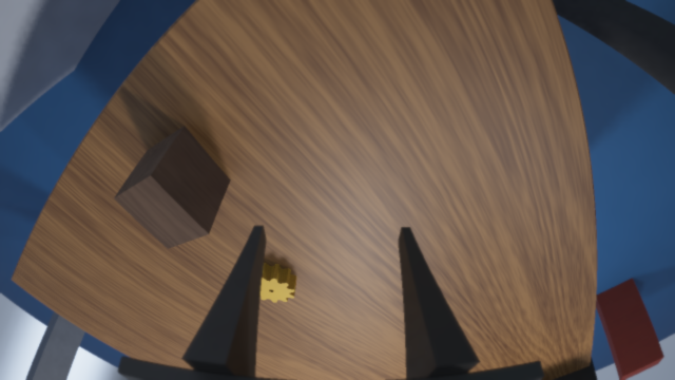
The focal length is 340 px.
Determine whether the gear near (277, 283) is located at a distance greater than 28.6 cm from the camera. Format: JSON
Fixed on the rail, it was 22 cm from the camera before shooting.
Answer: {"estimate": false}
